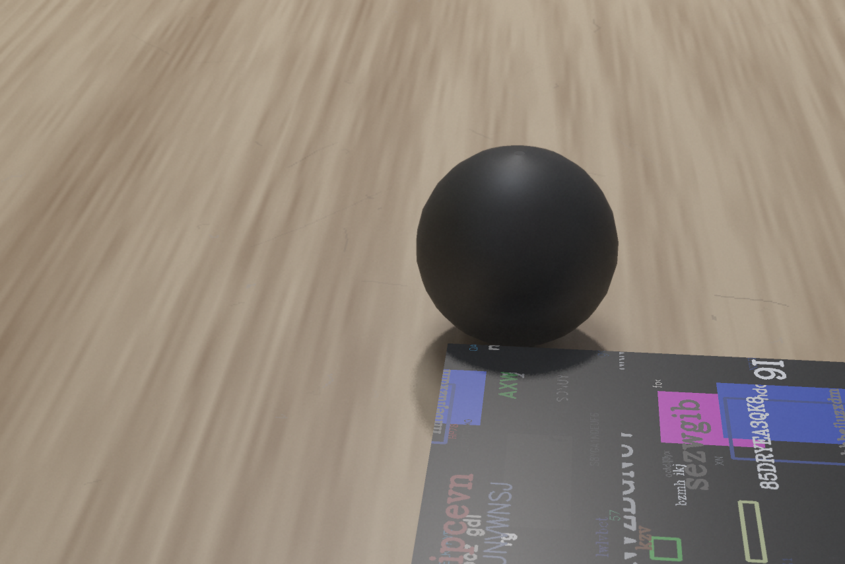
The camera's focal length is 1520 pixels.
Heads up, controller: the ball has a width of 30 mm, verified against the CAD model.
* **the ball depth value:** 217 mm.
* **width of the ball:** 30 mm.
